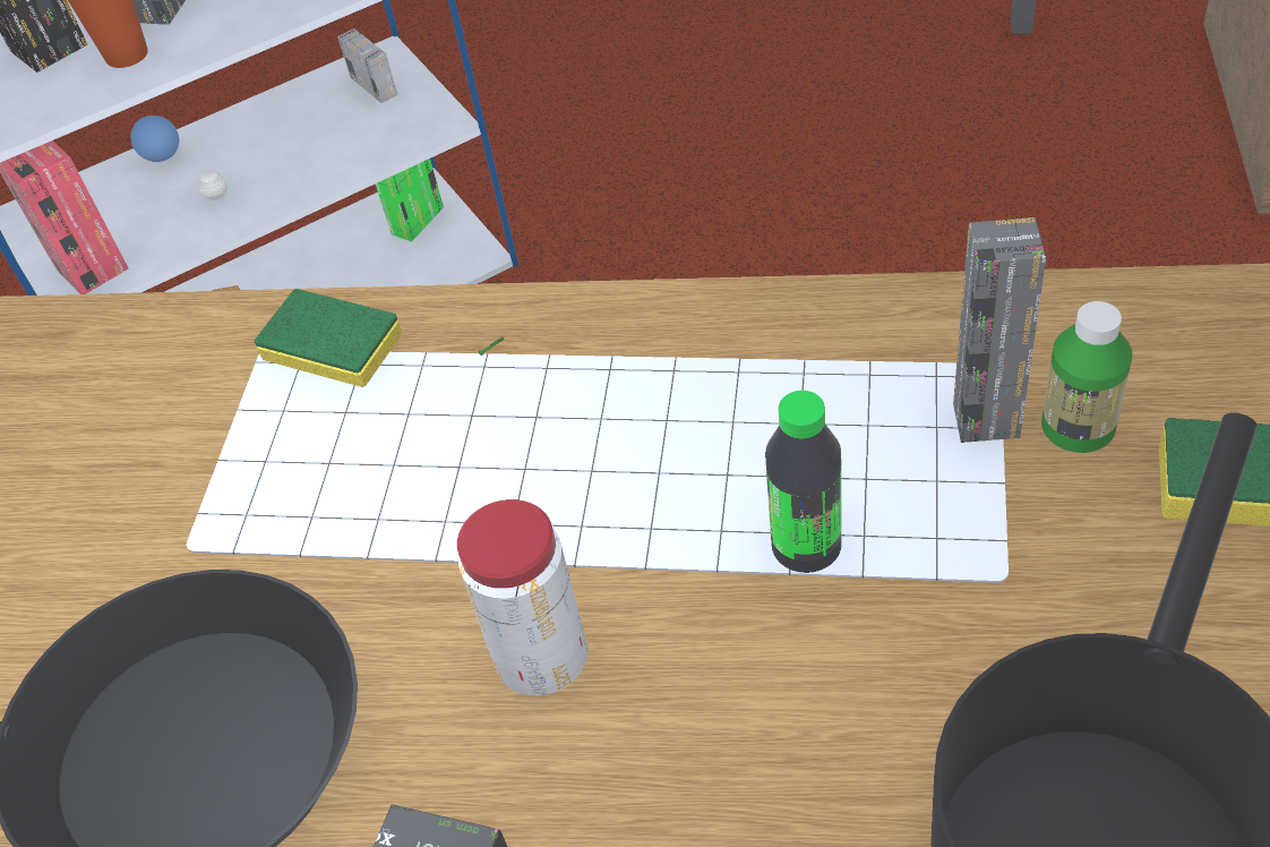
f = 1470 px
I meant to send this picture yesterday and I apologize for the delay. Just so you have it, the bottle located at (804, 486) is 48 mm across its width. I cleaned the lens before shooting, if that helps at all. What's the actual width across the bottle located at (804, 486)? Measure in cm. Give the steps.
Physical size ≈ 4.8 cm, as given
So the width is 4.8 cm.
